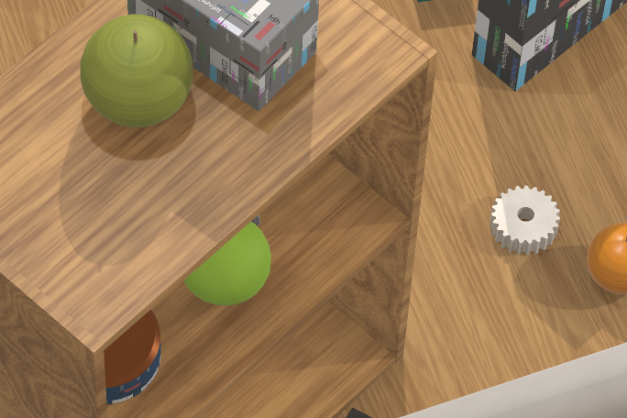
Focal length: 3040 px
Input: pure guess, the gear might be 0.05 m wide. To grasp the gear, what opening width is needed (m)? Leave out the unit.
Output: 0.06
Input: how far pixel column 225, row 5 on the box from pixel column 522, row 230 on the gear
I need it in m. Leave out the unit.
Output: 0.56
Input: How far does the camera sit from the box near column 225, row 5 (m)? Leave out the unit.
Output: 2.07
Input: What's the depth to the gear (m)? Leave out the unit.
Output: 2.55
